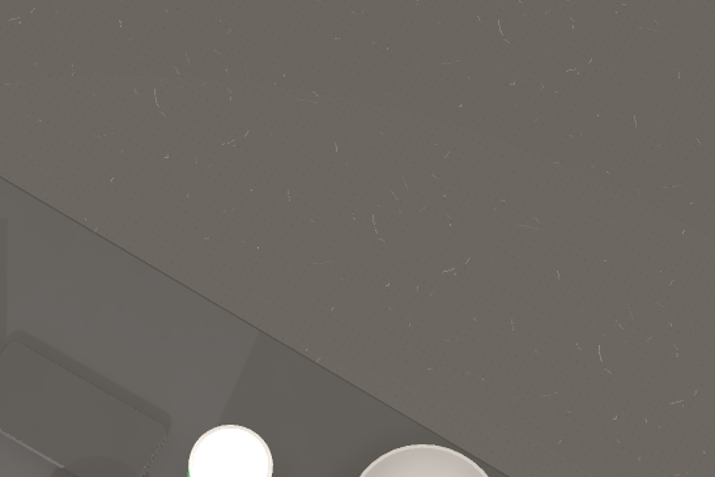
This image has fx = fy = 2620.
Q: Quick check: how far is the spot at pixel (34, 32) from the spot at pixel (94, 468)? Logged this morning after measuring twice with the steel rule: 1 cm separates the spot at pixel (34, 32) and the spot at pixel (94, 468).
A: I think there's been a mix-up: it looks like 1 m, not 1 cm.
